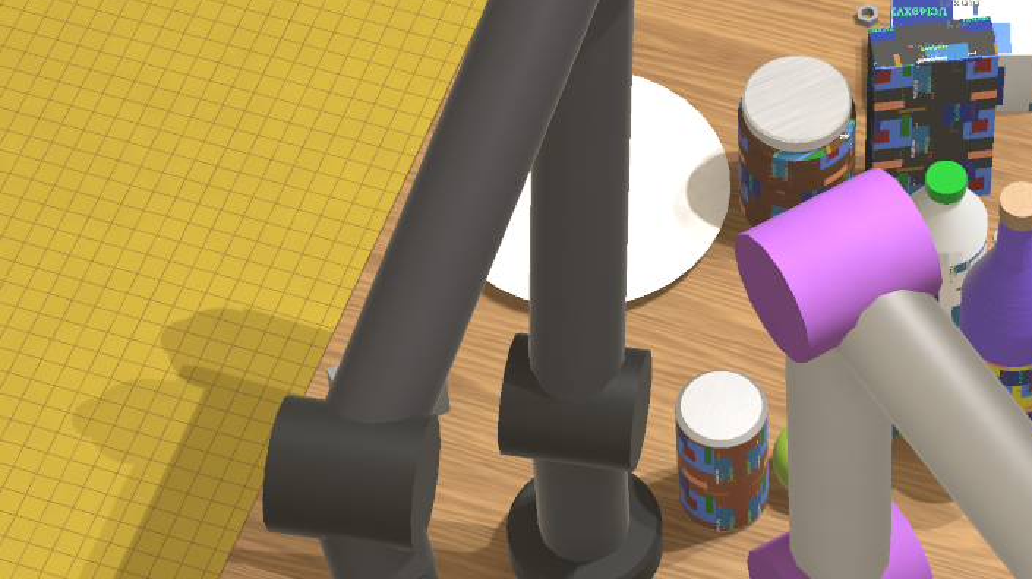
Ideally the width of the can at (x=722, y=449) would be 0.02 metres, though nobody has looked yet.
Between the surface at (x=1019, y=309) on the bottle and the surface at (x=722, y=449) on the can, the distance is 0.24 metres.
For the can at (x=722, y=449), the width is 0.06 metres.
